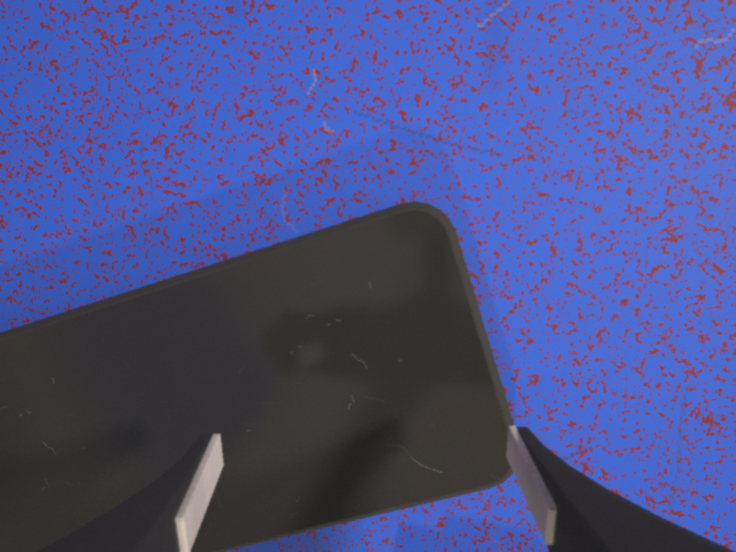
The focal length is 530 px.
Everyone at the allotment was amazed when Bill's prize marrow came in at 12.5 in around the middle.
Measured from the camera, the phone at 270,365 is 4.9 in away.
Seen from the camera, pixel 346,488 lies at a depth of 5 in.
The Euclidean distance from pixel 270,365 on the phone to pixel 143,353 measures 1.2 in.
